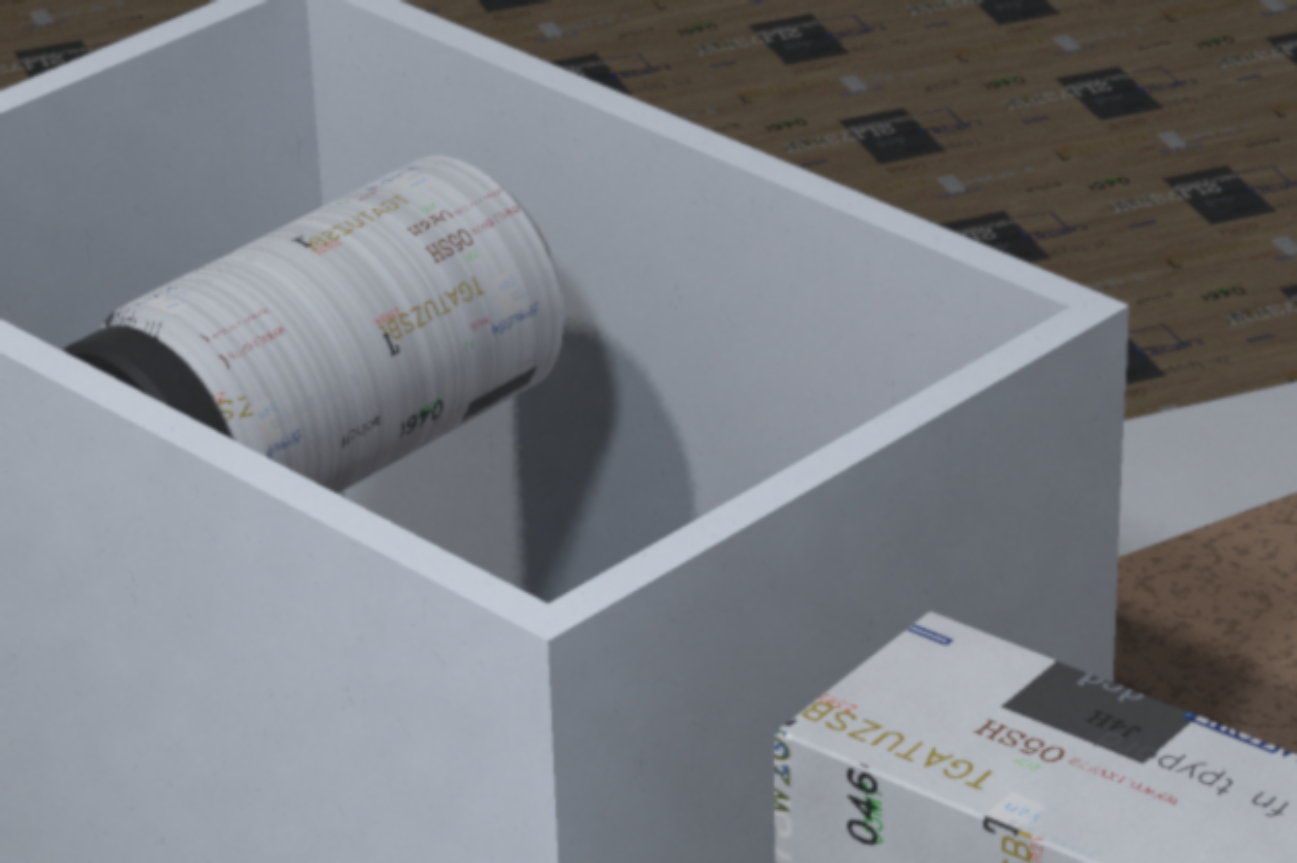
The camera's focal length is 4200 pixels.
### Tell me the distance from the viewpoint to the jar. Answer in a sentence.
It's roughly 105.3 cm from the lens.

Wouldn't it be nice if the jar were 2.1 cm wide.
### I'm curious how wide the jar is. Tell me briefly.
Probably around 6.6 cm.

